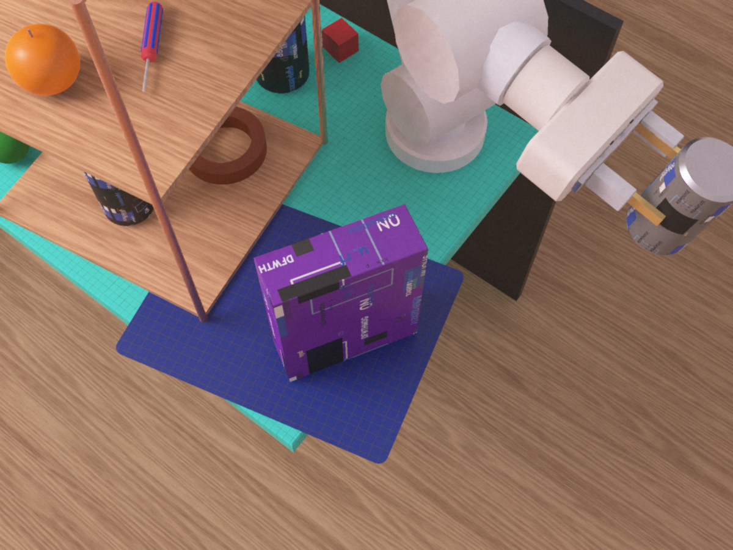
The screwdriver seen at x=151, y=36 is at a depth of 880 mm.
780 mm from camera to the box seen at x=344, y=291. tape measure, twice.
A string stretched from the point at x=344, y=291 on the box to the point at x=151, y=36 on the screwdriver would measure 304 mm.
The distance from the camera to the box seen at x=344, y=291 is 780 mm.
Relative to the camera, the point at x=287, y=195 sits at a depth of 1026 mm.
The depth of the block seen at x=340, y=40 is 1100 mm.
